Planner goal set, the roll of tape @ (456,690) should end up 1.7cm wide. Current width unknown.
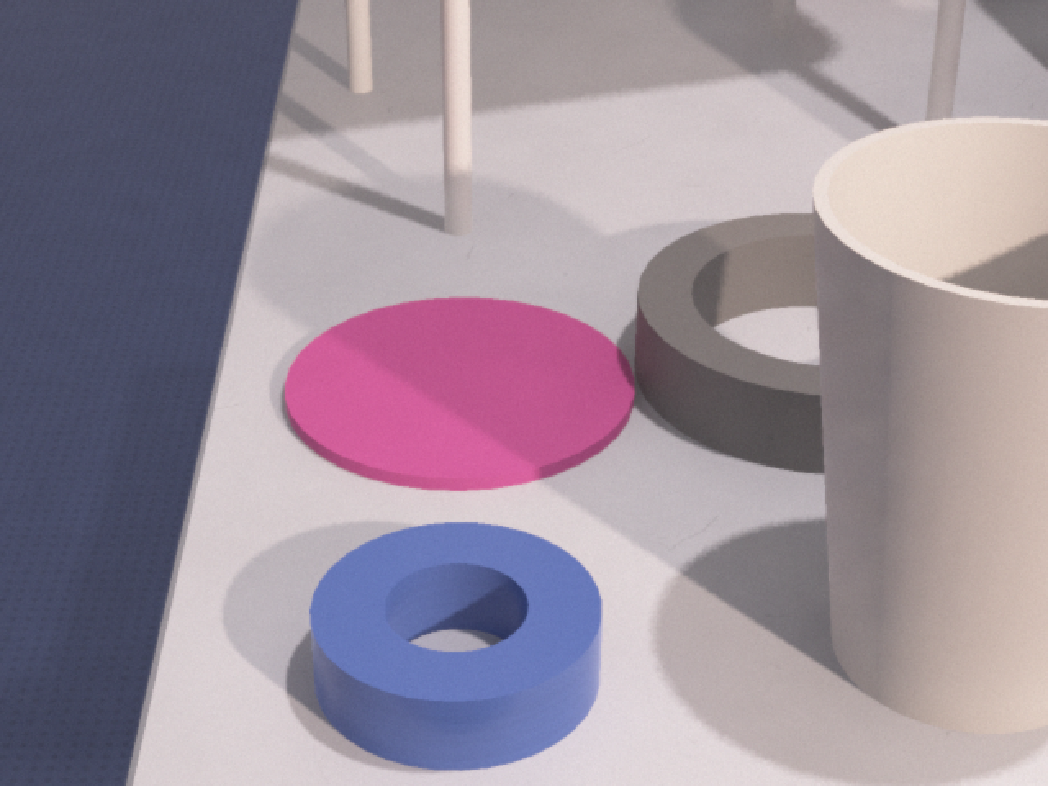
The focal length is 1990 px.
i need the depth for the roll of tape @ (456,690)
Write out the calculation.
Actual size ~ 6.2 cm
Opposite edges: (313, 646), (600, 646)
Size in the image = 600 - 313 = 287 px
Depth = focal length * actual size / size in the image = 1990 * 6.2 / 287 = 43.0 cm
